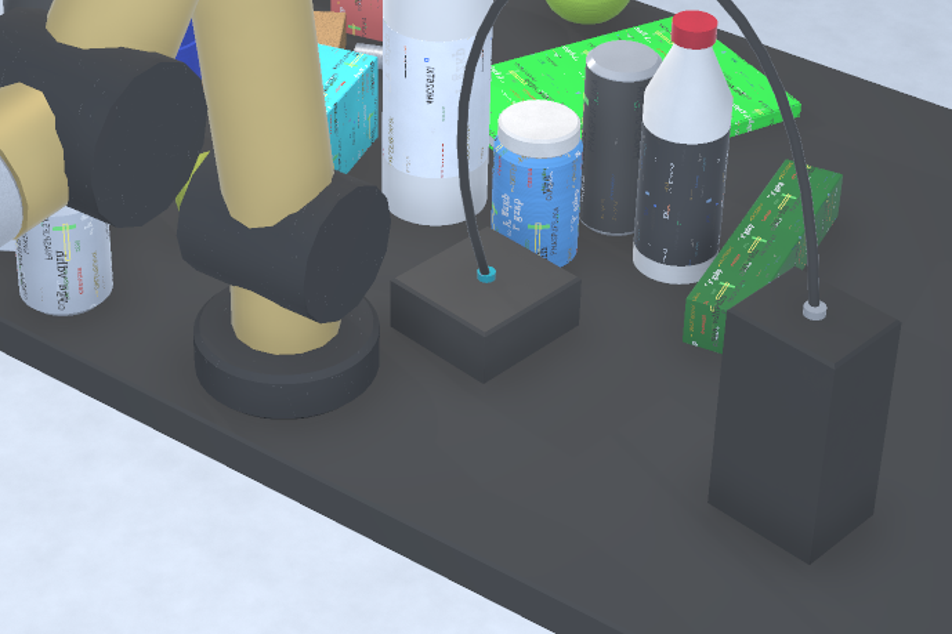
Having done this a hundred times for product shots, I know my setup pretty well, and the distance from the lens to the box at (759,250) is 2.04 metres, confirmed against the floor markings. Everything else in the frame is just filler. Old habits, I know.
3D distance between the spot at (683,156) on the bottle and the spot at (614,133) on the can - 0.09 metres
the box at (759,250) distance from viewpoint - 2.04 metres
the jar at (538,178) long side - 0.13 metres
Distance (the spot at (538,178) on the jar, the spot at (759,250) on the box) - 0.21 metres
